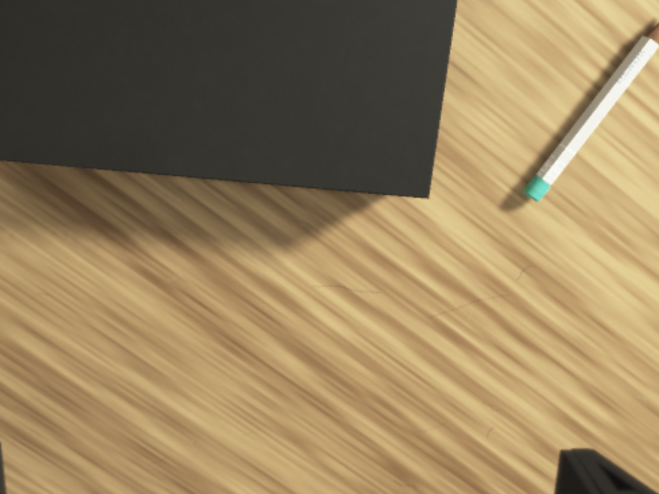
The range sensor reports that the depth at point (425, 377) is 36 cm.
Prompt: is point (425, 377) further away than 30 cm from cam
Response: yes

